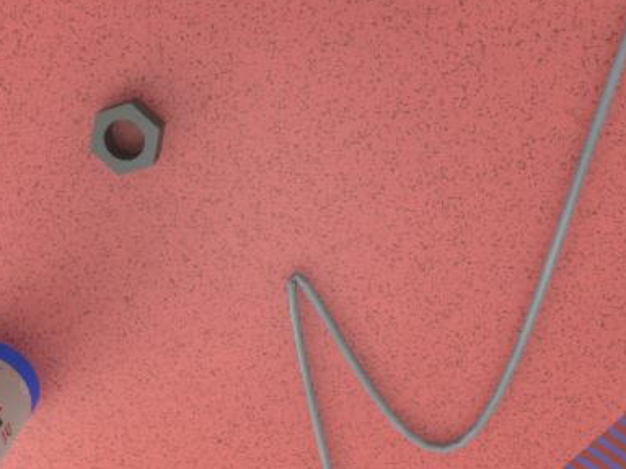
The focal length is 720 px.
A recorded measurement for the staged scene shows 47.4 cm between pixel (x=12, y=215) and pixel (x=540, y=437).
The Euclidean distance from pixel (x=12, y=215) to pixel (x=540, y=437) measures 47.4 cm.
